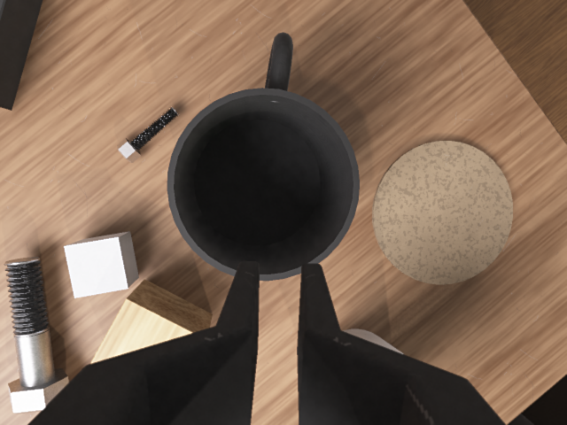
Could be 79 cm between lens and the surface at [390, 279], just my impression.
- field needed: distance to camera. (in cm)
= 32.7
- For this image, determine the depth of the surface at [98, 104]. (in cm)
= 30.1
